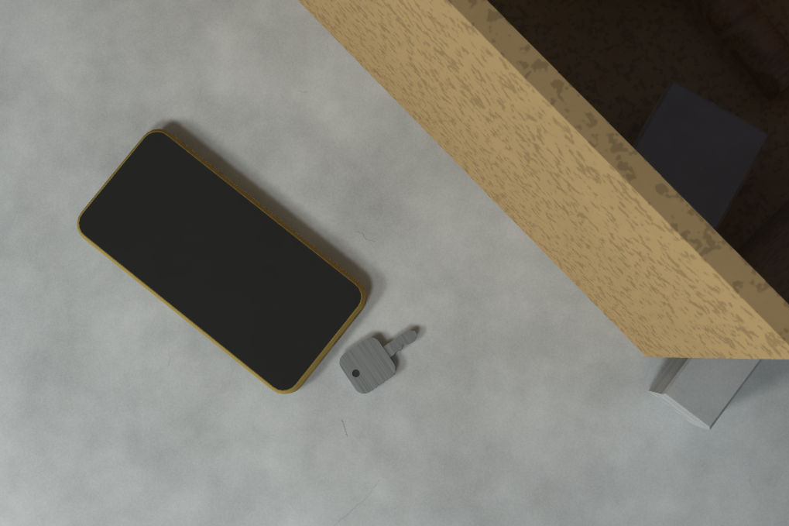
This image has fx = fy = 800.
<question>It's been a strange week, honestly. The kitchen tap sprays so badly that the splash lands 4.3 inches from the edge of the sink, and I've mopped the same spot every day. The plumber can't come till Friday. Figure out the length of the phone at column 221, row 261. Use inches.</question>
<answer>5.8</answer>
